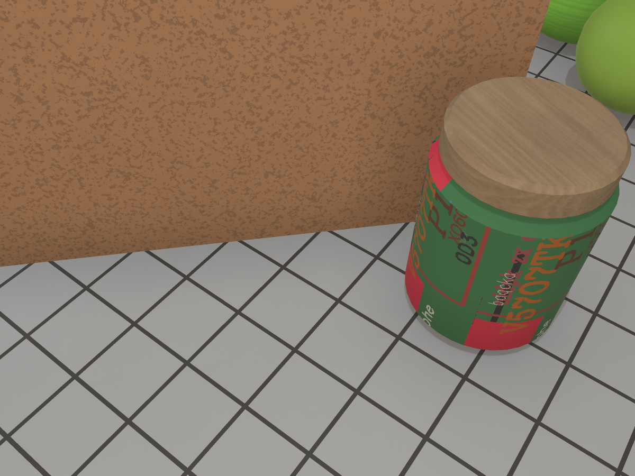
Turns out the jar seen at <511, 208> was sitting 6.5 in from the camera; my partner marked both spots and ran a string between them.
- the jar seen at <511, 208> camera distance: 6.5 in.
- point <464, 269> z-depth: 7.4 in.
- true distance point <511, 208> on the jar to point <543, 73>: 7.9 in.
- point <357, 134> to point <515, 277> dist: 3 in.
